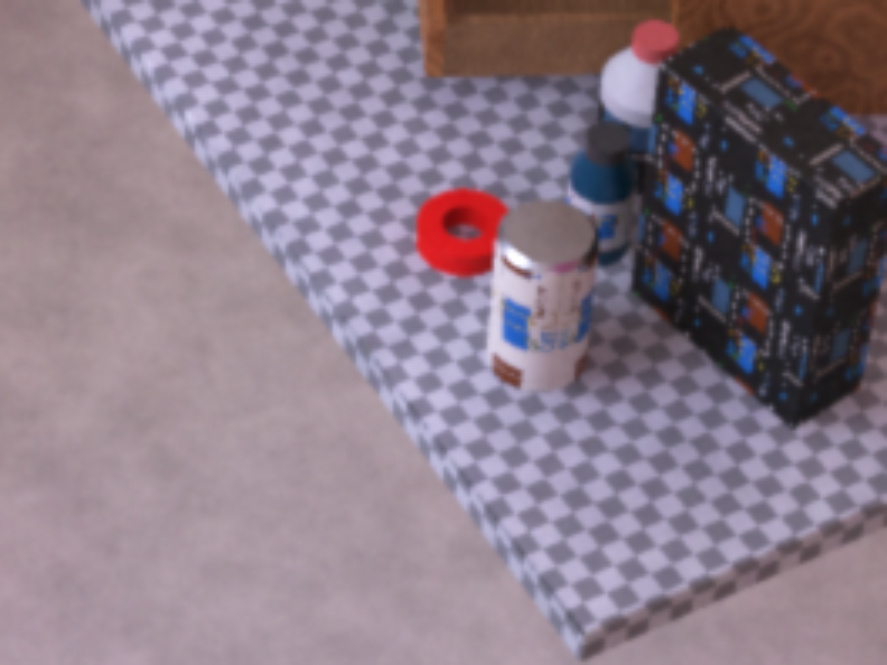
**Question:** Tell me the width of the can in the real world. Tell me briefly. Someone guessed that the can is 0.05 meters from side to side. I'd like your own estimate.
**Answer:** Roughly 0.07 meters.

